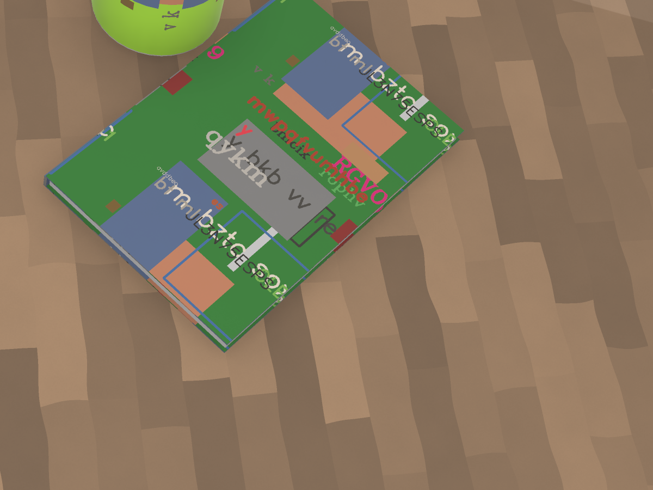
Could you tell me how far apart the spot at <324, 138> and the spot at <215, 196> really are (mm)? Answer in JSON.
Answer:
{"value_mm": 74}
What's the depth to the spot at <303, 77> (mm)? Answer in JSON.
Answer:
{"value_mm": 956}
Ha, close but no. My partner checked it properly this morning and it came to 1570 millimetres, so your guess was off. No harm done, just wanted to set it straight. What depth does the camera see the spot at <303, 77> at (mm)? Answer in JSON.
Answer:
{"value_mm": 1570}
